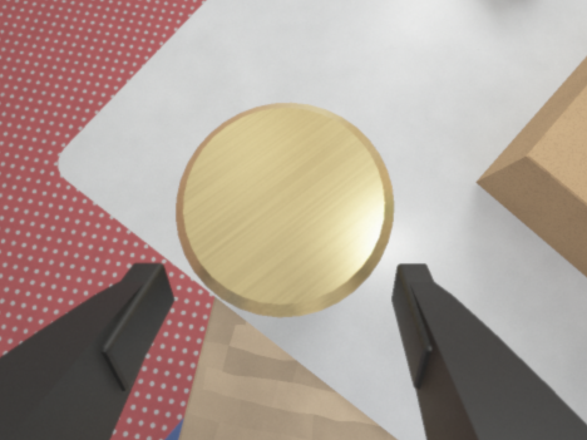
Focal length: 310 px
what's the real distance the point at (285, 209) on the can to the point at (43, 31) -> It comes to 1646 millimetres.
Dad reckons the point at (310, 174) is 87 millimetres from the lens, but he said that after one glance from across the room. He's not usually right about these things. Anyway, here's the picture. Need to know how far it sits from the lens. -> About 91 millimetres from the camera.
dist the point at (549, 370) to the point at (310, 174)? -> Approximately 212 millimetres.
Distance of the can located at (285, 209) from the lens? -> Close to 90 millimetres.
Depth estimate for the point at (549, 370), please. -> About 187 millimetres.
